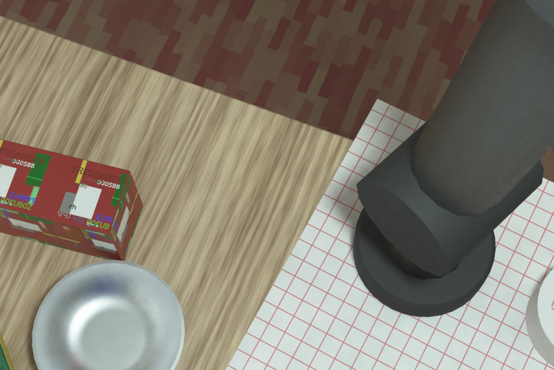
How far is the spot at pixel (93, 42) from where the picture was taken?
198 cm
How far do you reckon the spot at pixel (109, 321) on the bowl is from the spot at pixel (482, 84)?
50 cm
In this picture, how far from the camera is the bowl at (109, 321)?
94 cm
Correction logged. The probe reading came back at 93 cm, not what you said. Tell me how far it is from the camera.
93 cm
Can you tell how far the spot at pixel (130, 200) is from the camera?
92 cm
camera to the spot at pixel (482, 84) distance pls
56 cm
